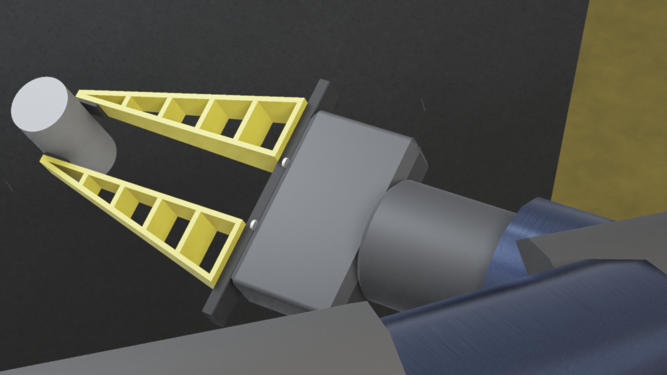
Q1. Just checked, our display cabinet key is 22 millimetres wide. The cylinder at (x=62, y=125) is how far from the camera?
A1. Seen from the camera, the cylinder at (x=62, y=125) lies at a depth of 808 millimetres.

